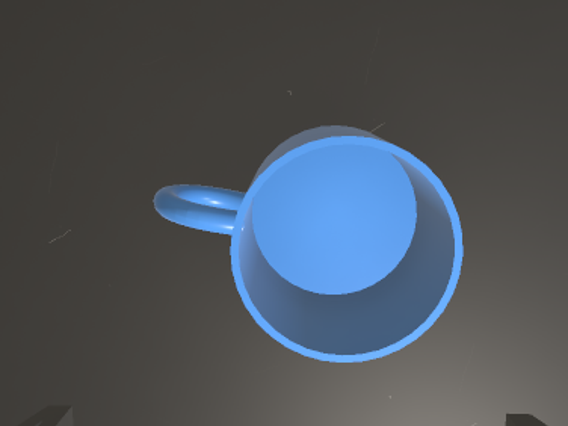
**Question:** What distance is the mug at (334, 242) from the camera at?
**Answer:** 35.9 centimetres

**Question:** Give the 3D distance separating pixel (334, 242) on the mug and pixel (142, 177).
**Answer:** 9.9 centimetres

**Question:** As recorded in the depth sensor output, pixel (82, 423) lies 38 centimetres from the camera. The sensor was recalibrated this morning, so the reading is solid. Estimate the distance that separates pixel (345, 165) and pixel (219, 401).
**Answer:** 13.8 centimetres

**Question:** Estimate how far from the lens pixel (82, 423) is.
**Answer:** 38 centimetres

